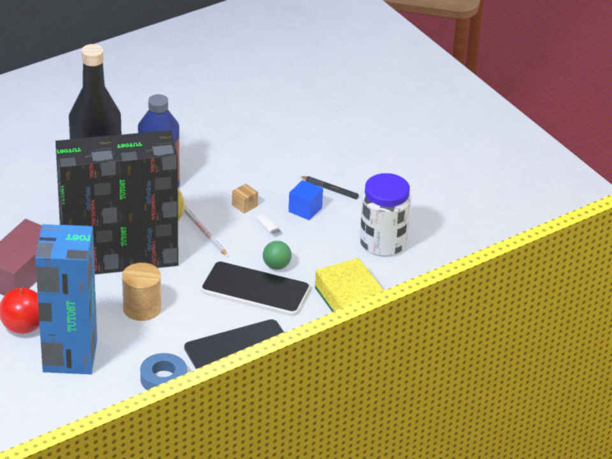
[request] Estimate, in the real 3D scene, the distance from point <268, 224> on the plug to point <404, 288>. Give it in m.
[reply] About 0.74 m
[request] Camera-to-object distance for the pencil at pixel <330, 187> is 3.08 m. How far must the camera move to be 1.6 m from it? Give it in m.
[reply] 1.48 m
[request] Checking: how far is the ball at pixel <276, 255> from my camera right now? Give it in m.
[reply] About 2.91 m
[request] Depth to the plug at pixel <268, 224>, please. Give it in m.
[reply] About 3 m
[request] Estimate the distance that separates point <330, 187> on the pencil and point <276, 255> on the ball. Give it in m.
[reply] About 0.21 m
